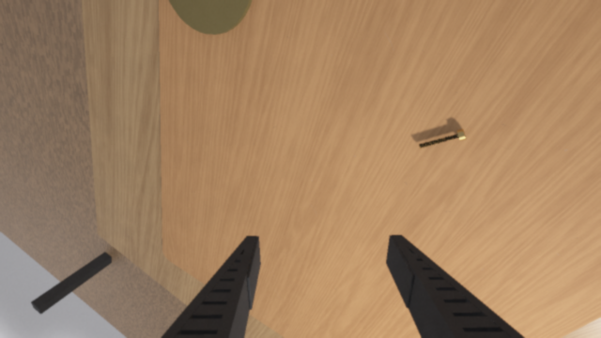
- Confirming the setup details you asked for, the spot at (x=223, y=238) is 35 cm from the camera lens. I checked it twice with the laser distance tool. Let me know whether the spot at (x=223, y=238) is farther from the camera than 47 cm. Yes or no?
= no
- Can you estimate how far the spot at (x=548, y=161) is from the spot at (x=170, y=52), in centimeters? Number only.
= 32
